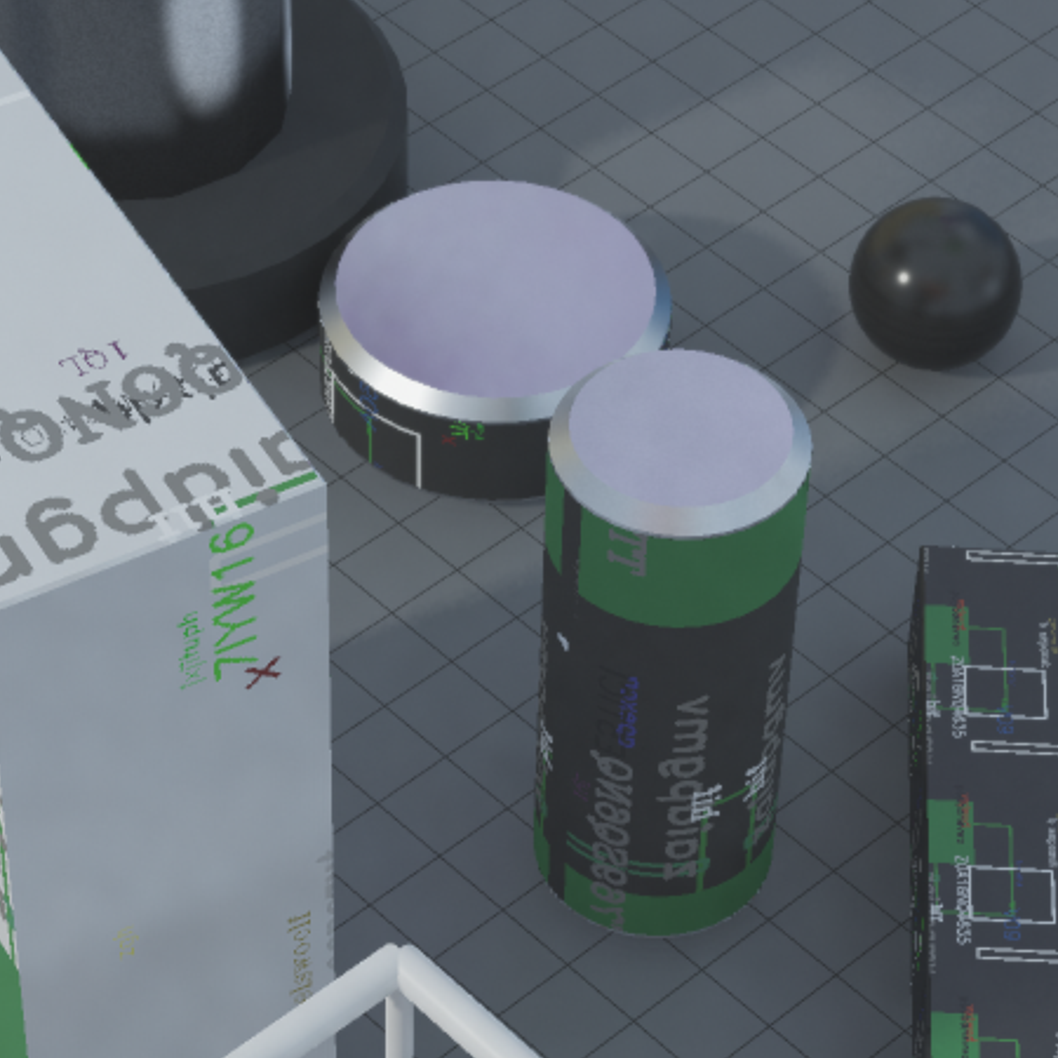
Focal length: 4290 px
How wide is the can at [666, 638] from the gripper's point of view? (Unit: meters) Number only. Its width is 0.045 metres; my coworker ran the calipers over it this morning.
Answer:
0.045
